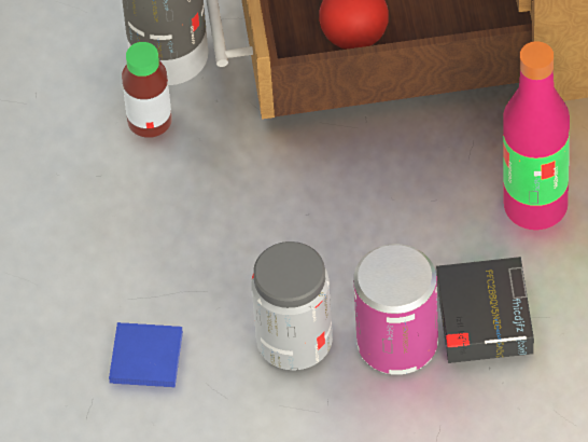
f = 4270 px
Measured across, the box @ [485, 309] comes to 0.08 metres.
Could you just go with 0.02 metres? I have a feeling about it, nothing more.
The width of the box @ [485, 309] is 0.08 metres.
